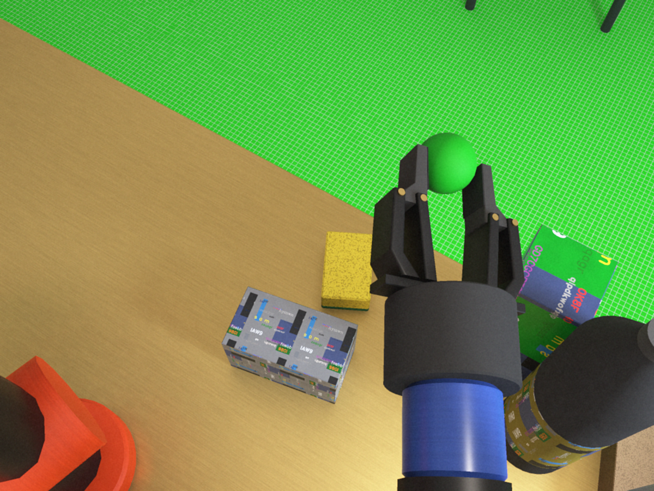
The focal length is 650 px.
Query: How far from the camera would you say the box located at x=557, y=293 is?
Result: About 565 mm from the camera.
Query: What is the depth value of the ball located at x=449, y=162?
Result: I'd estimate 401 mm.
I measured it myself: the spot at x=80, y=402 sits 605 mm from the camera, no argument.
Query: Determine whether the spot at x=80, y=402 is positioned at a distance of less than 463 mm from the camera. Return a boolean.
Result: False
